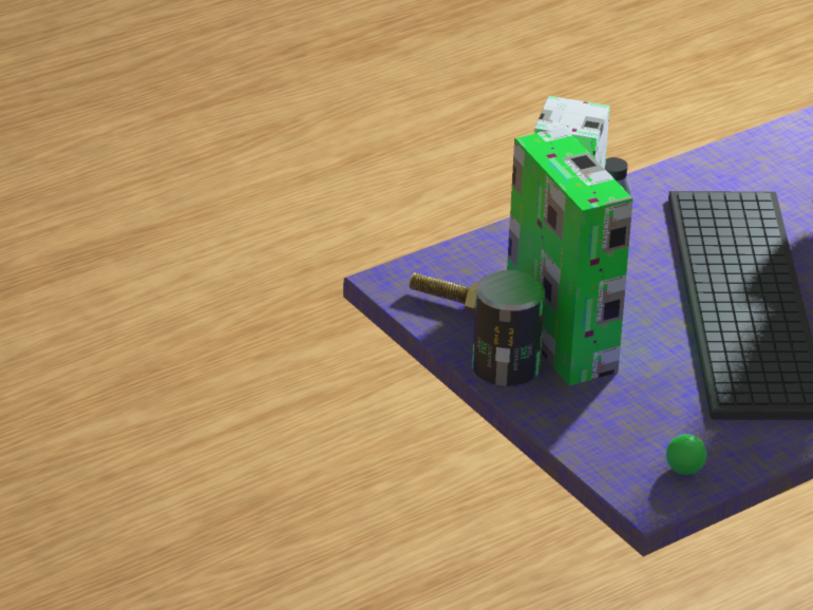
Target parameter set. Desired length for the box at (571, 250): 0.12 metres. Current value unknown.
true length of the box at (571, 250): 0.26 metres
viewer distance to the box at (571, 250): 3.15 metres
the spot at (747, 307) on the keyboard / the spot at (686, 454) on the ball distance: 0.31 metres
